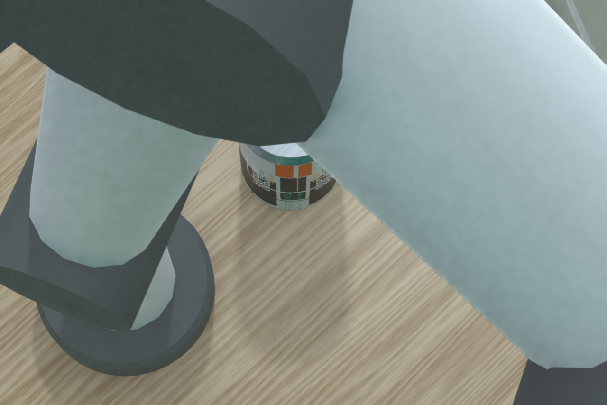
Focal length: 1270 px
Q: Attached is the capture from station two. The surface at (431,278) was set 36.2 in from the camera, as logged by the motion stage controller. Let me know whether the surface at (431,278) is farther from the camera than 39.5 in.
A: no
